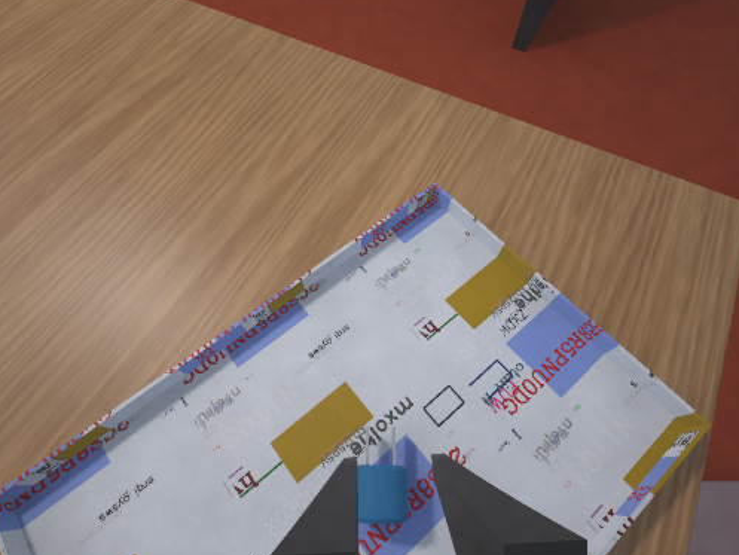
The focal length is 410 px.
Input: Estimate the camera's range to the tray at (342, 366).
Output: 22.7 cm
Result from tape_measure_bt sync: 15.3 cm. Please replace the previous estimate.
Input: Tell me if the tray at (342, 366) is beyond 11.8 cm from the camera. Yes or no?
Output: Yes
